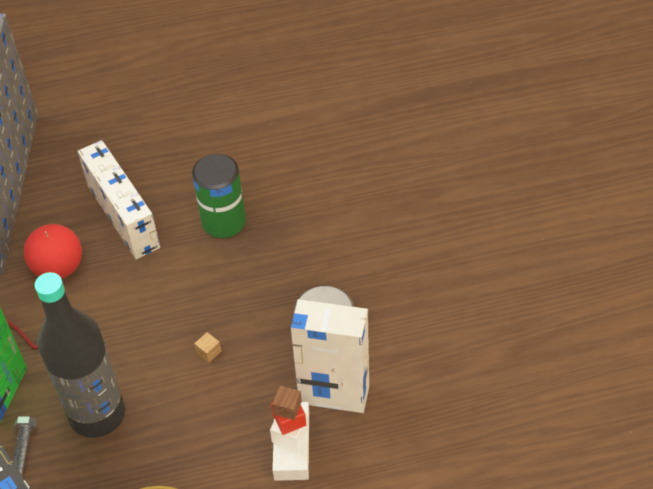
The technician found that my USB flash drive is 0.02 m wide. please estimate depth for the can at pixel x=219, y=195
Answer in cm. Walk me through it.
Real size ≈ 6.4 cm
Opposite edges: (197, 199), (241, 192)
Size in pixels = √((241 - 197)² + (199 - 192)²) = 45 px
Focal length ≈ 1240 px
Depth = focal length × real size / size in pixels = 1240 × 6.4 / 45 = 176.4 cm
